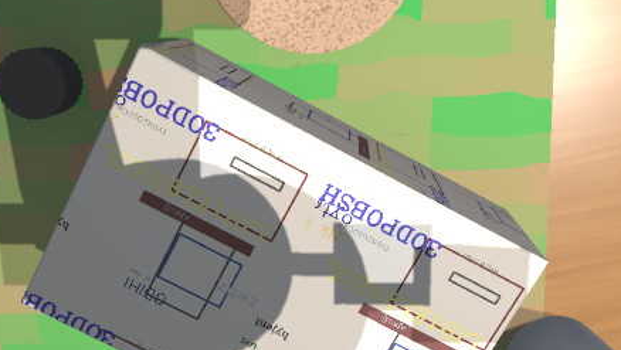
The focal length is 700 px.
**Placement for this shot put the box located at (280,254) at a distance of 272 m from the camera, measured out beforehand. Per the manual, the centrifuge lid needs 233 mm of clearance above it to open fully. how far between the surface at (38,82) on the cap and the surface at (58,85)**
Approximately 9 mm

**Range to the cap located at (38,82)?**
Approximately 320 mm

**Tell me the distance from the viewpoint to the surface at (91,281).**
Approximately 278 mm

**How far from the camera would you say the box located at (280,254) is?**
About 272 mm, going by the photo. Is 272 m a typo?

